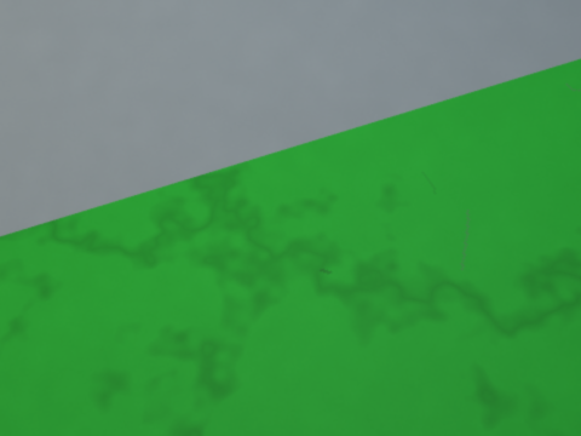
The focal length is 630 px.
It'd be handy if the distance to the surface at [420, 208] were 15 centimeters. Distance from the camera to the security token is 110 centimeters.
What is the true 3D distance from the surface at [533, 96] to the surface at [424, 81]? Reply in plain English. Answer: A string stretched from the surface at [533, 96] to the surface at [424, 81] would measure 3.8 centimeters.
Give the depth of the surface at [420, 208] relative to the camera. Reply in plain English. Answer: Measured from the camera, the surface at [420, 208] is 19 centimeters away.
